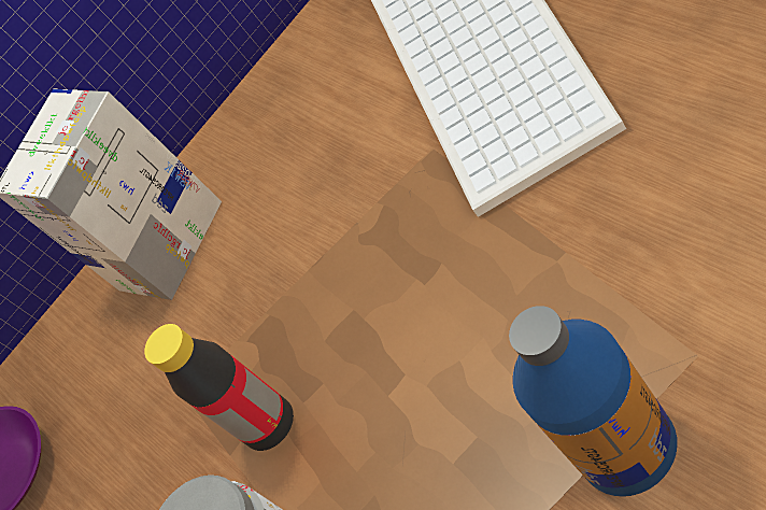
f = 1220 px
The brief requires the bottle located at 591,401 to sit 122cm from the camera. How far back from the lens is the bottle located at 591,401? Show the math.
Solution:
Actual size: about 6.4 cm
Edges: (546, 435), (630, 361)
Apparent size = sqrt((630 - 546)^2 + (435 - 361)^2) = 112 px
Distance from the camera = focal length * actual size / apparent size = 1220 * 6.4 / 112 = 69.7 cm
